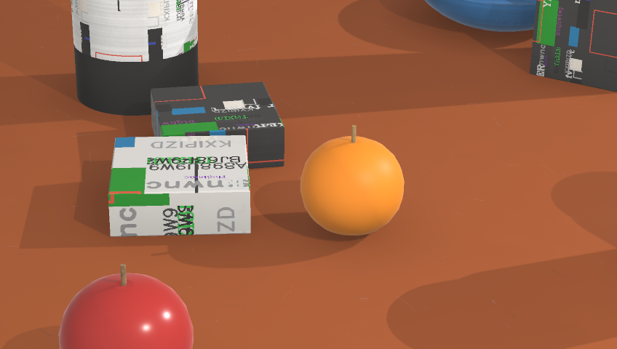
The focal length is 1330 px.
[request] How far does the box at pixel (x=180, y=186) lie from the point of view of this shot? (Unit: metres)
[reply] ~0.766 m
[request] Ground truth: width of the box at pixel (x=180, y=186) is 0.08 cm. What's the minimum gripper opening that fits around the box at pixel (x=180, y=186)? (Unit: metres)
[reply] About 0.08 m, going by the photo. Is 0.08 cm a typo?
